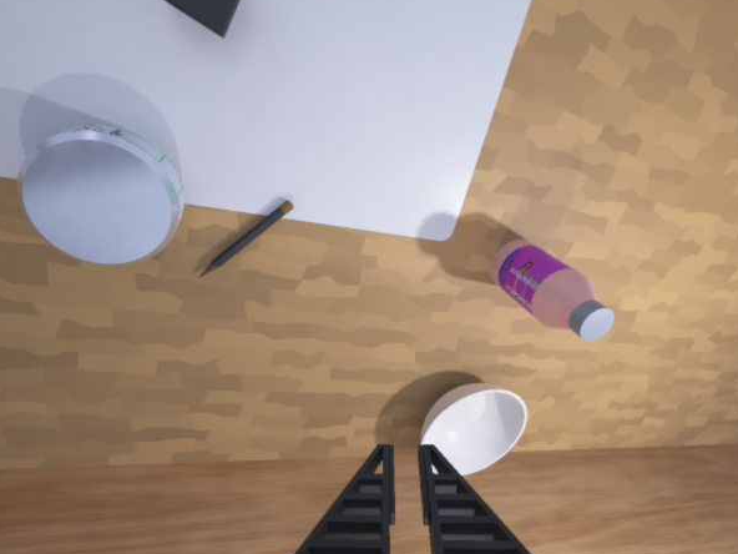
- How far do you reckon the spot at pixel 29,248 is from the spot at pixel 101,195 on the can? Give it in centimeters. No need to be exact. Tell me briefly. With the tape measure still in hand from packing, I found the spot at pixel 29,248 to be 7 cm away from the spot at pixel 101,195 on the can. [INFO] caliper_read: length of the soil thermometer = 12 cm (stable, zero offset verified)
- Straight line: 7 cm.
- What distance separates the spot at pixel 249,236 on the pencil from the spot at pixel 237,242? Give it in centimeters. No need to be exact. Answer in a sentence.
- I get 1 cm.
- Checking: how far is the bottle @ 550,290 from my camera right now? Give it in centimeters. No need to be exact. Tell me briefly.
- Depth: 27 cm.
